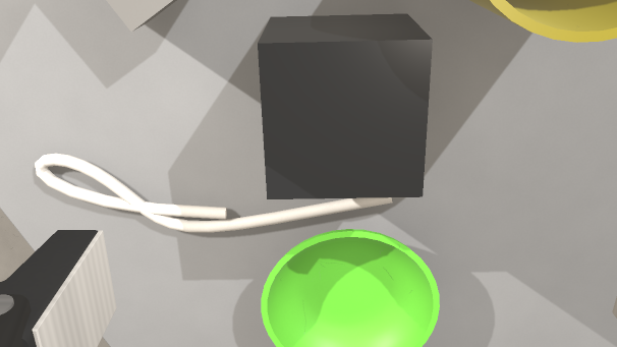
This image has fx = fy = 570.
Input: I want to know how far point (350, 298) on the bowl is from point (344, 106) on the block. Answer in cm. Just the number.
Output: 13
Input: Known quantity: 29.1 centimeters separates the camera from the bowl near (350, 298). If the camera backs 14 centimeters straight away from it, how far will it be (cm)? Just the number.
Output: 43.1
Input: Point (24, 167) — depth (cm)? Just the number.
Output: 26.8
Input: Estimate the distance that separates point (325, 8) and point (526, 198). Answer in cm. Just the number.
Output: 13.1
